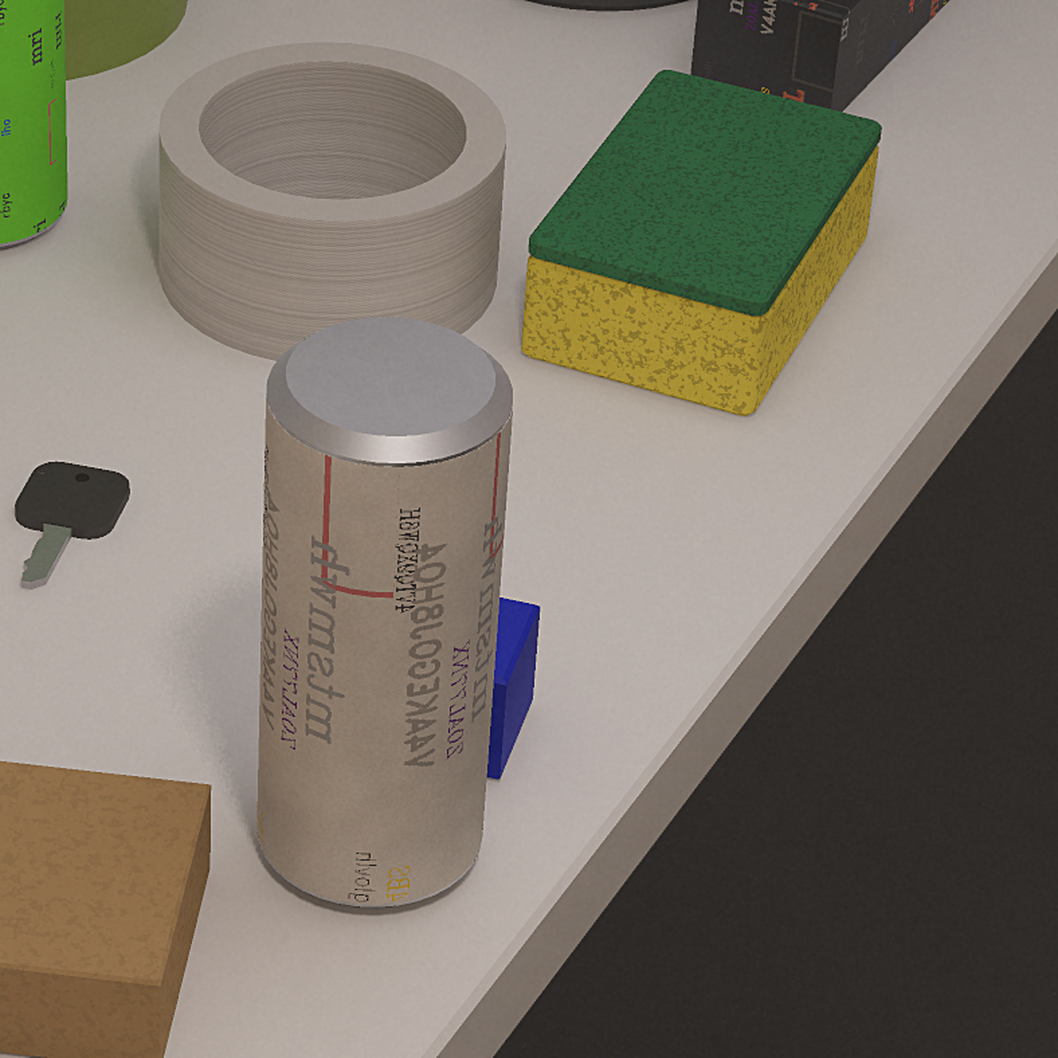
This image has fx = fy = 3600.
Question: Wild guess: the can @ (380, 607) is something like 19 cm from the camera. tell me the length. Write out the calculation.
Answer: Depth ≈ 80.5 cm
Opposite edges: (375, 907), (391, 316)
Apparent size = √((391 − 375)² + (907 − 316)²) = 591 px
Real size = depth × apparent size / focal length = 80.5 × 591 / 3600 = 13.2 cm
